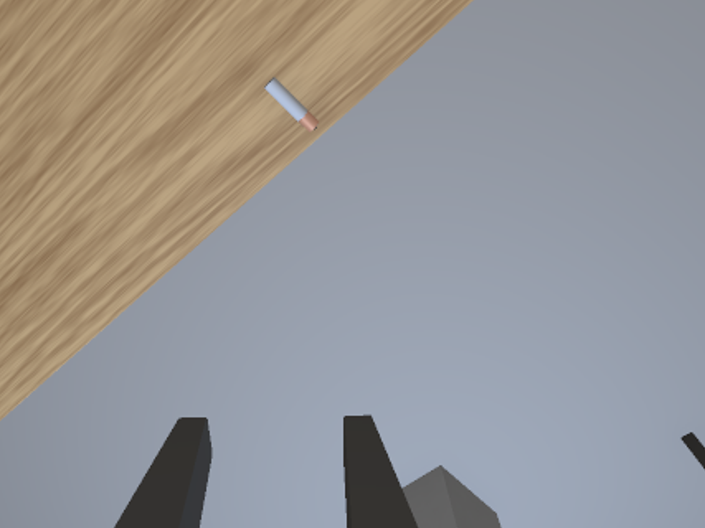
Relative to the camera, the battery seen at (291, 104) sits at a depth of 15 in.
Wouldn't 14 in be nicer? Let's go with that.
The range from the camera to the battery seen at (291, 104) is 15 in.
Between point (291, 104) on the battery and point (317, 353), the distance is 45 in.
